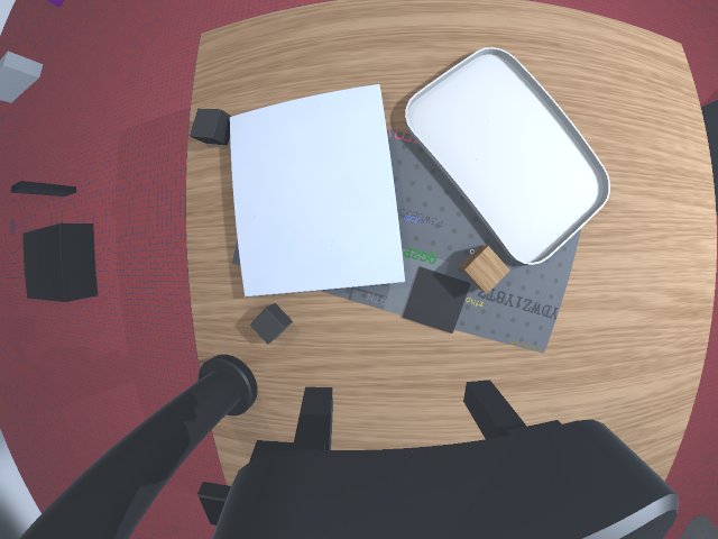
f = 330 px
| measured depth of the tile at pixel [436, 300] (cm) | 37.9 |
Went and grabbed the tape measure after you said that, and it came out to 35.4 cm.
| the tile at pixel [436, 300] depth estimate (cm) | 35.4 |
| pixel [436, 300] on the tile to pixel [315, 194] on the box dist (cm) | 17.4 |
